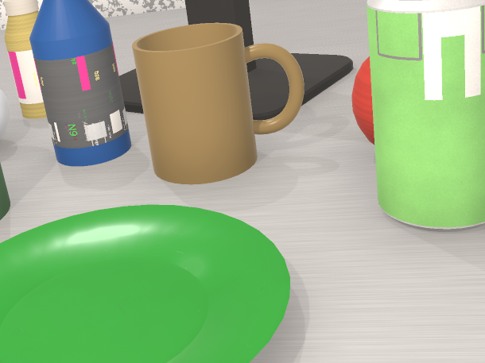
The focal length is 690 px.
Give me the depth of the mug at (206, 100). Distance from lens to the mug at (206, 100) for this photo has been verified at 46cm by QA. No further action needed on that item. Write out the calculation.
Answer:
Distance from the camera ≈ 46.0 cm (as stated)
No estimate is needed, so the answer is 46.0 cm.
